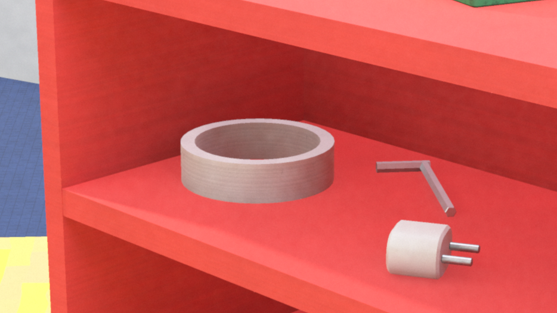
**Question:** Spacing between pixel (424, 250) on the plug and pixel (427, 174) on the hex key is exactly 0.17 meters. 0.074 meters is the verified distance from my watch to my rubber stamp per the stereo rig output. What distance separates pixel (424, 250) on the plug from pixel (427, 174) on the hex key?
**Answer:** 0.17 meters

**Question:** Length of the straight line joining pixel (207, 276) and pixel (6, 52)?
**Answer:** 4.77 meters

